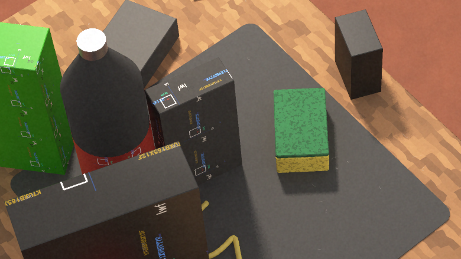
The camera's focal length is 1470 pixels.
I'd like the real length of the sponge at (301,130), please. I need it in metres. 0.1
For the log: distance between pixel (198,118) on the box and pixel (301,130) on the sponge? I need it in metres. 0.16
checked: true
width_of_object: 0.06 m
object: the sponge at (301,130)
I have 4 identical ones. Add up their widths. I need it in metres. 0.24
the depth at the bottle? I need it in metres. 1.48
